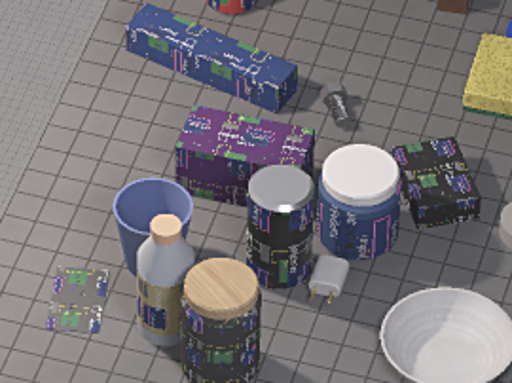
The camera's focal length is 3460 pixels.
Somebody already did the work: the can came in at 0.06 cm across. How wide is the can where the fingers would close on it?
Roughly 0.06 m. The 0.06 cm figure must have the wrong number or unit.
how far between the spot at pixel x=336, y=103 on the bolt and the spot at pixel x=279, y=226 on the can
0.28 m
